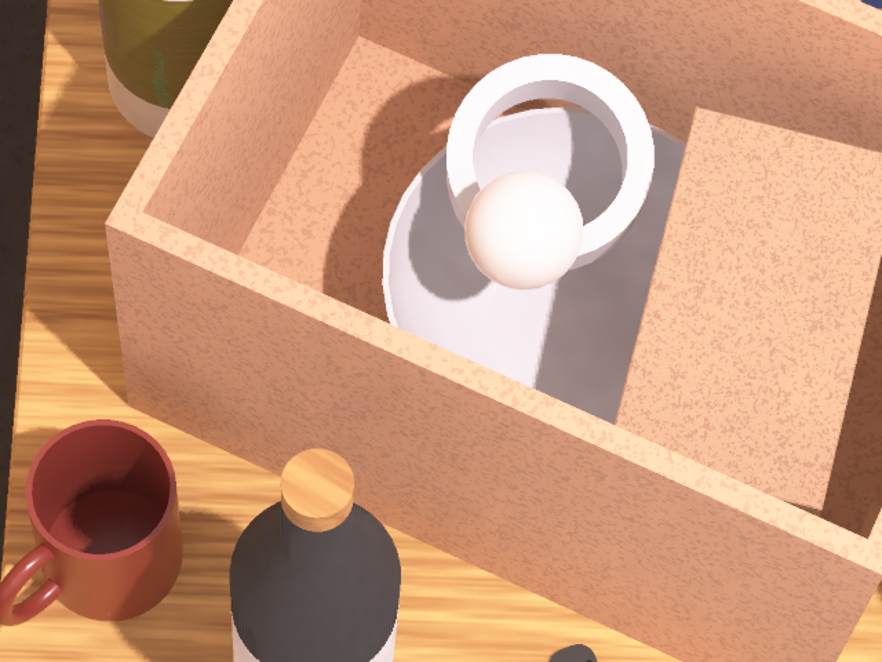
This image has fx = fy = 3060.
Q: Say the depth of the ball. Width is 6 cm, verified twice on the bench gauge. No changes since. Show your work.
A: Physical size = 6.0 cm, as given
Opposite edges: (465, 230), (582, 230)
Size in pixels = 582 − 465 = 117 px
Distance = focal length × physical size ÷ size in pixels = 3060 × 6.0 ÷ 117 = 156.9 cm
